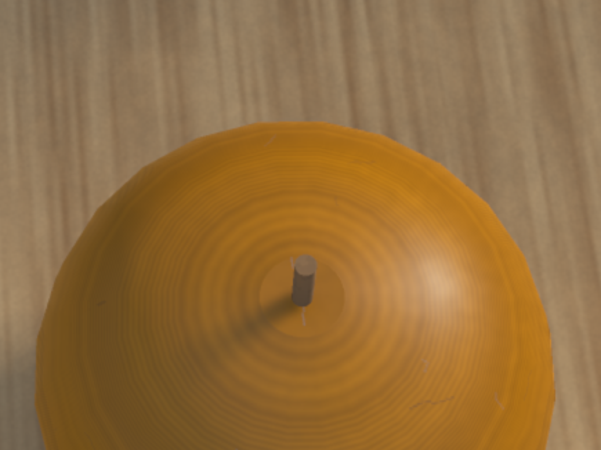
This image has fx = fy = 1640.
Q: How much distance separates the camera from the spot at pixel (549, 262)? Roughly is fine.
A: Maybe 26 centimetres.
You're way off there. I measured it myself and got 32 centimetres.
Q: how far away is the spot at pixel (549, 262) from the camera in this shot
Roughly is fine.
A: The depth is 32 centimetres.
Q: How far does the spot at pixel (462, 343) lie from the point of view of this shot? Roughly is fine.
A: Depth: 24 centimetres.
